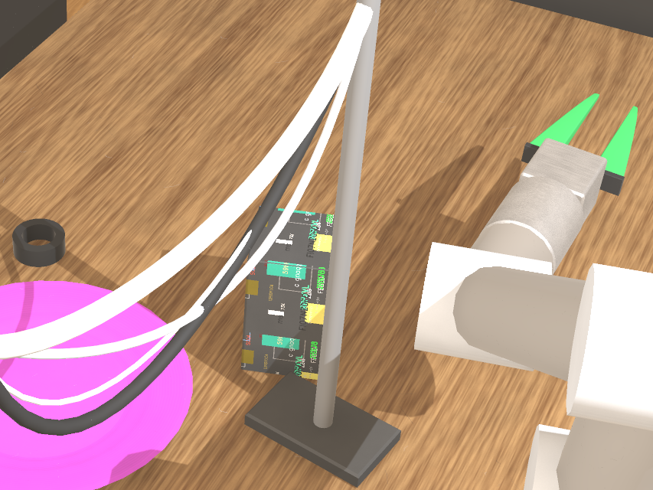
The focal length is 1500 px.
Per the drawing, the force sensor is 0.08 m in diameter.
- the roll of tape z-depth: 1.4 m.
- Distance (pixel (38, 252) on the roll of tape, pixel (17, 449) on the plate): 0.2 m.
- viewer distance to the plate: 1.2 m.
